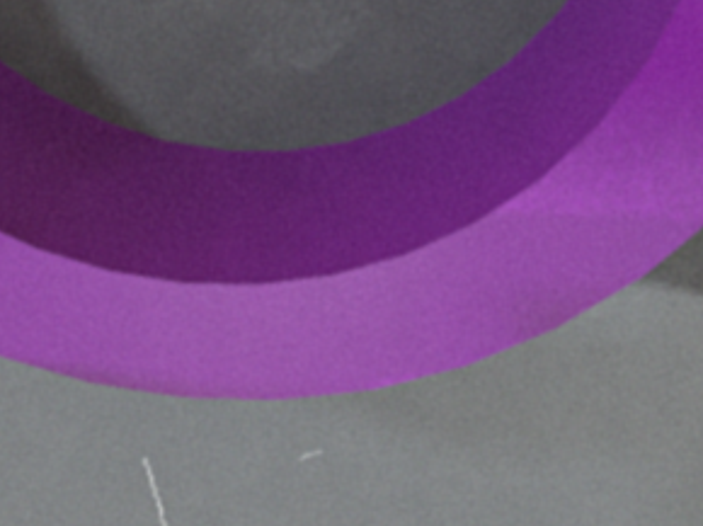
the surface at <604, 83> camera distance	87 mm
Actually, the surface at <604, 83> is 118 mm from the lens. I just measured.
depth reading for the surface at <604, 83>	118 mm
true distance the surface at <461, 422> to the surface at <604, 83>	82 mm
